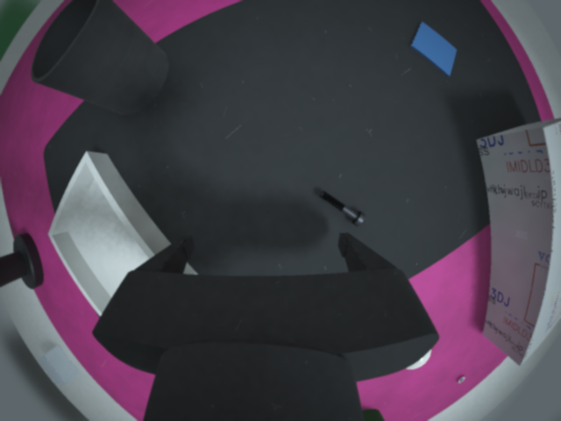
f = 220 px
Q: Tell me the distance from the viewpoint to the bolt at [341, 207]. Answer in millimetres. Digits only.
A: 157
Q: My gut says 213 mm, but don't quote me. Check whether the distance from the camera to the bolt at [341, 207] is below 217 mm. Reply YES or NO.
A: YES
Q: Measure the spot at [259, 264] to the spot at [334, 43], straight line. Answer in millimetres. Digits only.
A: 199
